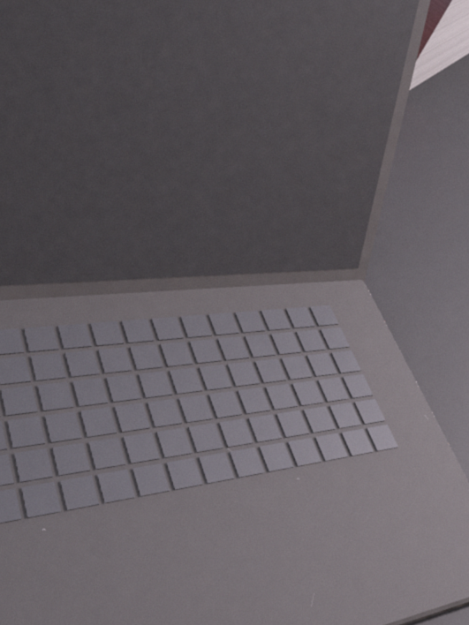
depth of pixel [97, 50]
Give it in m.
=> 0.407 meters
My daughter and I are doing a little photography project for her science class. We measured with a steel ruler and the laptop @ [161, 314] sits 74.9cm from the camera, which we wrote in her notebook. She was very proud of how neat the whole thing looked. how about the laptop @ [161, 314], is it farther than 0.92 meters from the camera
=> no
